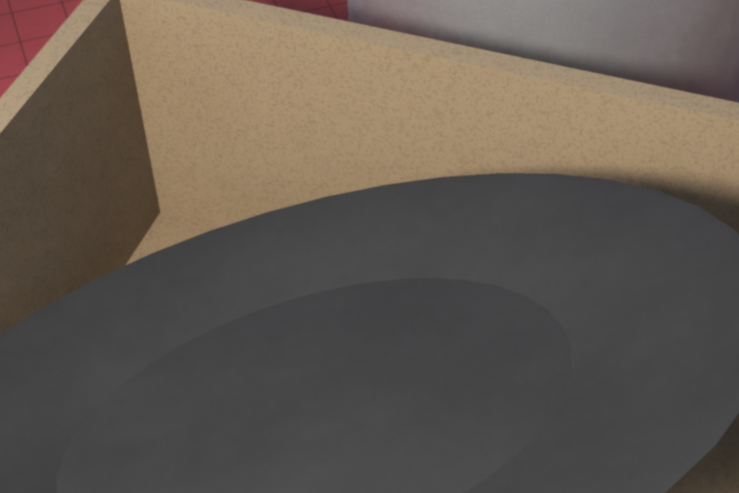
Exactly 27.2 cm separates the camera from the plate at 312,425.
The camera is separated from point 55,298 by 39.6 cm.
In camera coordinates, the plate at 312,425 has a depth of 27.2 cm.
